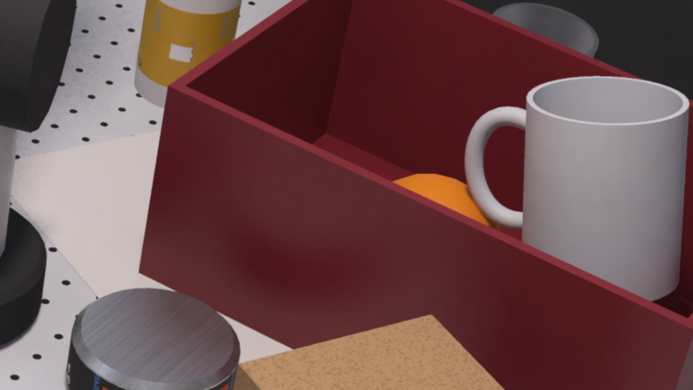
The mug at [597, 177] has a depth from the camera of 118 cm.
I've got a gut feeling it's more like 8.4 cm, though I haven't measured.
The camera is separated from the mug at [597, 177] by 118 cm.
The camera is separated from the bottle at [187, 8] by 139.4 cm.
